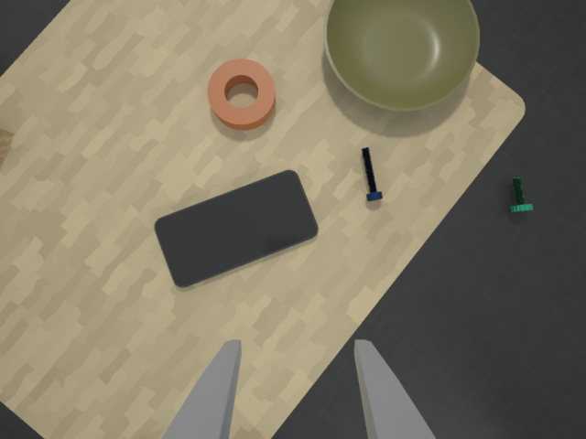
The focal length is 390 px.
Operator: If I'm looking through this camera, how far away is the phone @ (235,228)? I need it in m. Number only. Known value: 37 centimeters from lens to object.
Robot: 0.37
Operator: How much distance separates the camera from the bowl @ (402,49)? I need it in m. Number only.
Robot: 0.39
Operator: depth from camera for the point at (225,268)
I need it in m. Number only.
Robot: 0.367
